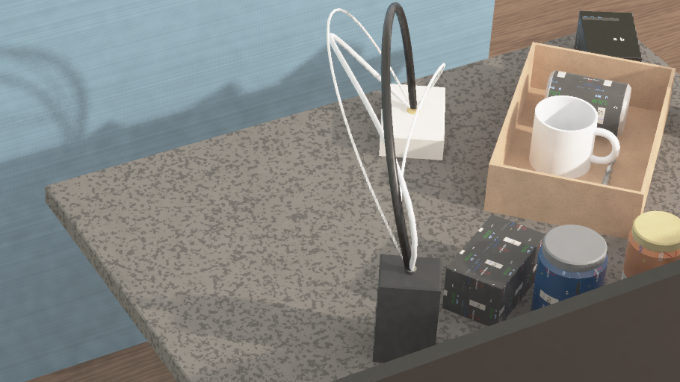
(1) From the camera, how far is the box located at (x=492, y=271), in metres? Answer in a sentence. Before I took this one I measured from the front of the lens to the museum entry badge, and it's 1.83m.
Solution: The distance between the lens and the box located at (x=492, y=271) is 2.55m.
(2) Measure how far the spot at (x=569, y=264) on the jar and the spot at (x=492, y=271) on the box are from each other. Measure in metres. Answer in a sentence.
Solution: Measured point to point, the spot at (x=569, y=264) on the jar and the spot at (x=492, y=271) on the box are 0.1m apart.
